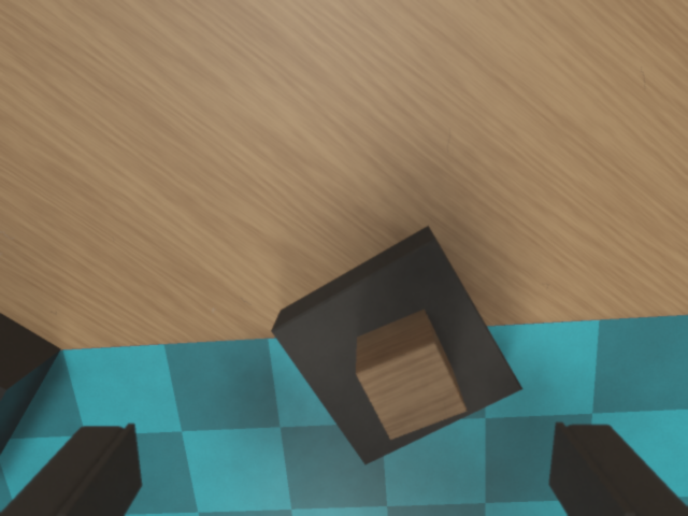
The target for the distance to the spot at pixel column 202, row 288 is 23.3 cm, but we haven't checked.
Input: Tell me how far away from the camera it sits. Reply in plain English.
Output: Around 19.3 cm.
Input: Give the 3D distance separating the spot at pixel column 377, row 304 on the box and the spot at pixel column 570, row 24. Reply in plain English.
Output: It's about 11.5 cm.
